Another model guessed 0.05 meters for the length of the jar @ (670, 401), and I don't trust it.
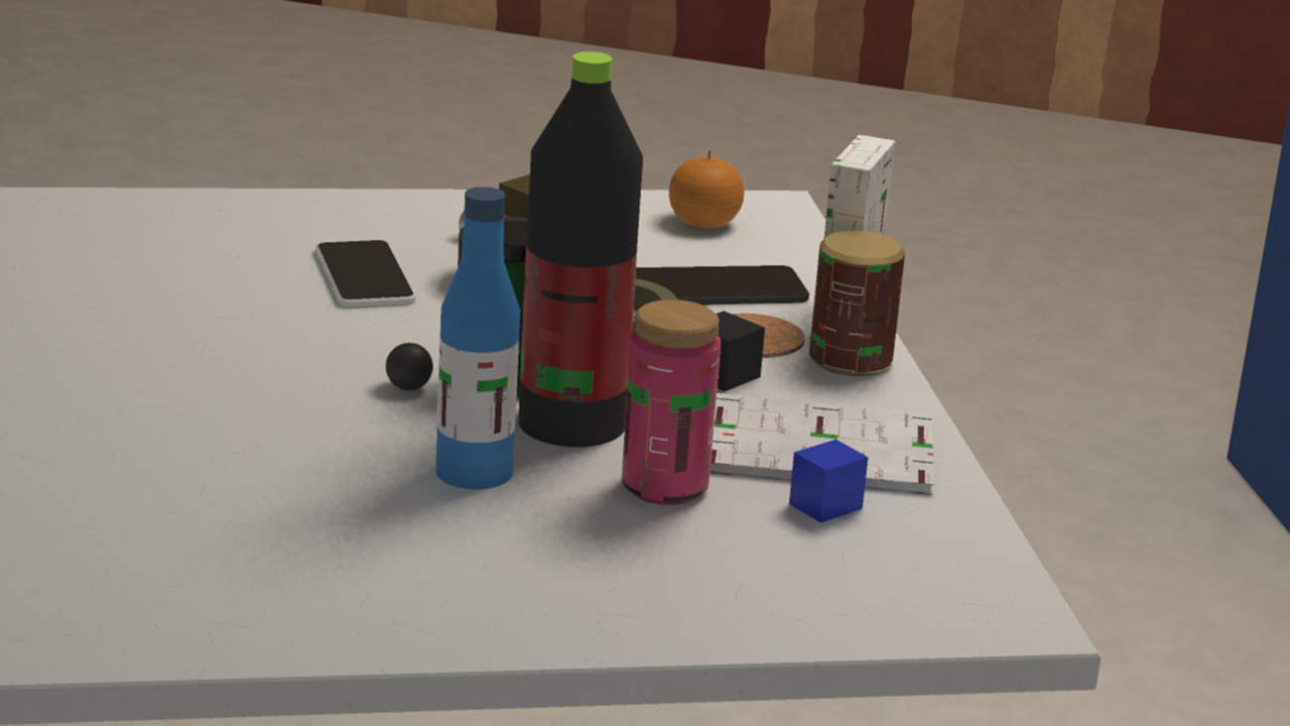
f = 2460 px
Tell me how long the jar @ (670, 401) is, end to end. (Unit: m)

0.16 meters

